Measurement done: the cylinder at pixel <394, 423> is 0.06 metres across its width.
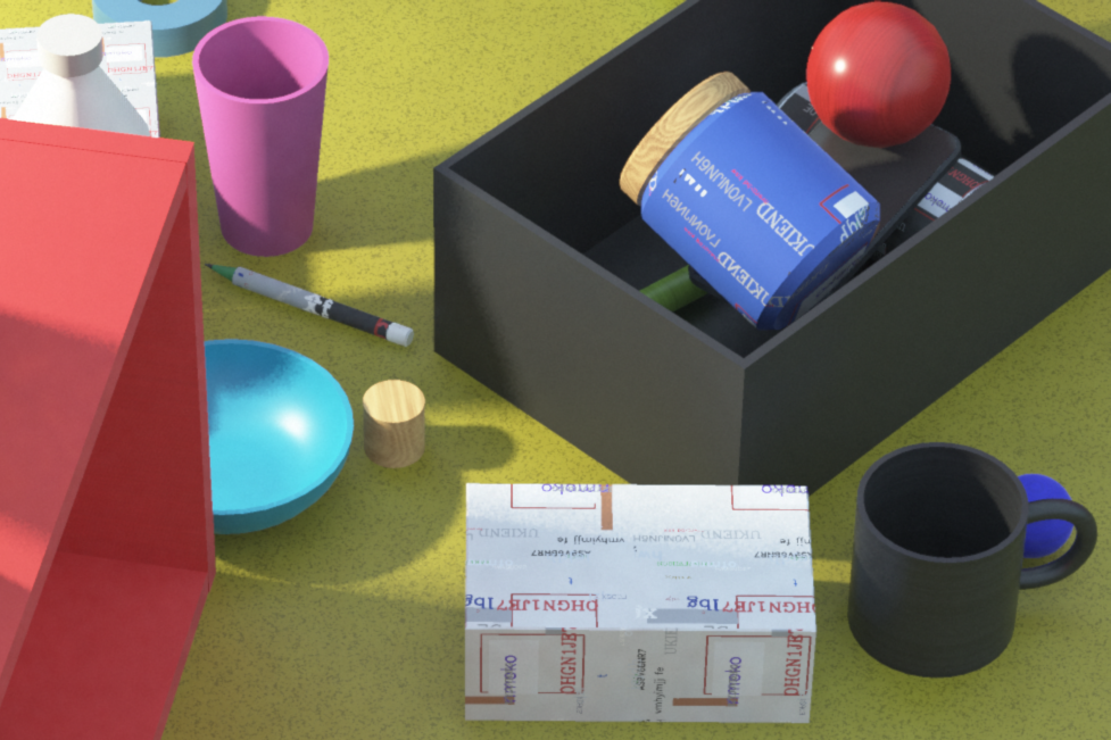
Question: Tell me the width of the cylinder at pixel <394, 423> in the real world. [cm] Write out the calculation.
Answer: Real size ~ 6.0 cm (as stated)
There's nothing to calculate: the width is 6.0 cm.
